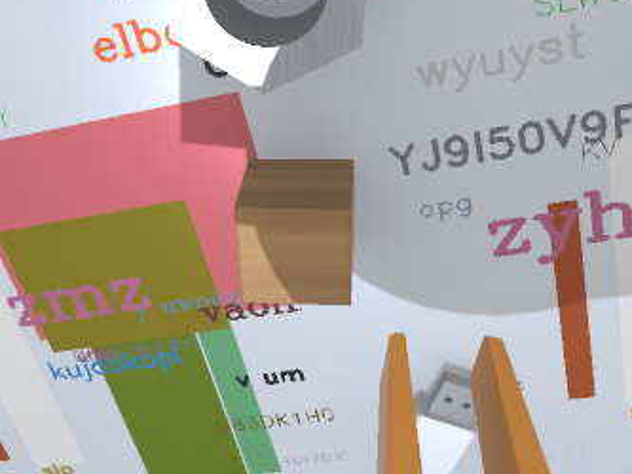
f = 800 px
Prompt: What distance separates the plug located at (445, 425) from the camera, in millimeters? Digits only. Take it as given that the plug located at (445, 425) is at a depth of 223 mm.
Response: 223

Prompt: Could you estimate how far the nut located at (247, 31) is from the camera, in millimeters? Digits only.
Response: 164

